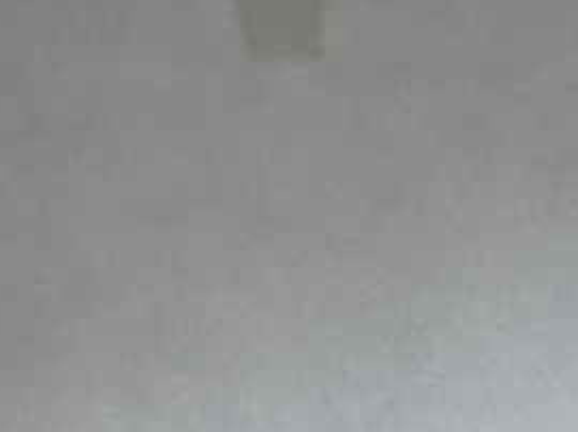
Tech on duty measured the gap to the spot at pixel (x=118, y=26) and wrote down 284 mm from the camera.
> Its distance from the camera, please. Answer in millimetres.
284 mm
